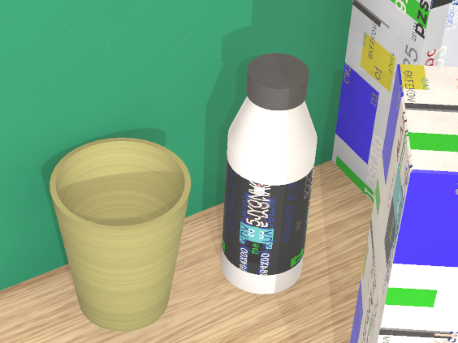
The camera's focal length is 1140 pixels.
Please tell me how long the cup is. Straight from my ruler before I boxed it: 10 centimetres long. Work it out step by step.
Actual size = 10.0 cm (your figure)
There's nothing to calculate: the length is 10.0 cm.
